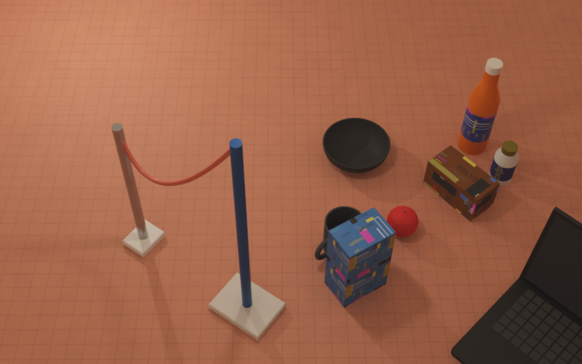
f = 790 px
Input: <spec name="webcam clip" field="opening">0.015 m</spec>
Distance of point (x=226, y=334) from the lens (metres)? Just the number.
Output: 1.38
